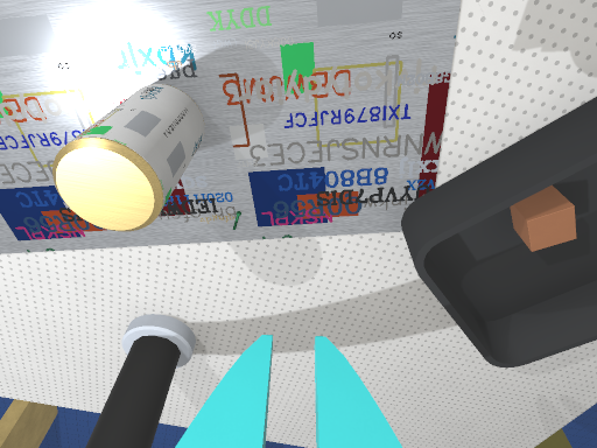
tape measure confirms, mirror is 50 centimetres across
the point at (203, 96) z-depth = 31.4 centimetres
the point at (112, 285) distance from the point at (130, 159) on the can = 28.6 centimetres
